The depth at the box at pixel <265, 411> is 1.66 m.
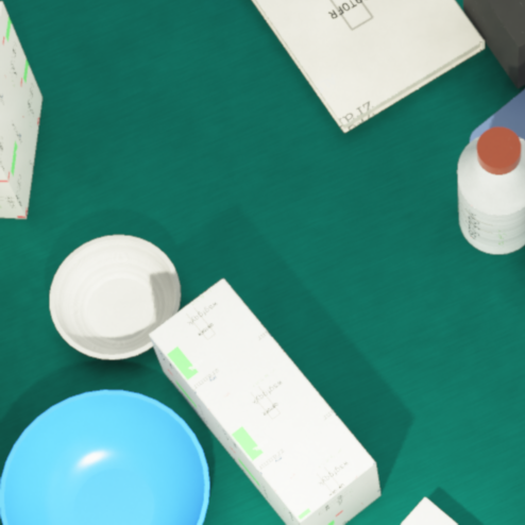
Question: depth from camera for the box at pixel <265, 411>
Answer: 1.66 m

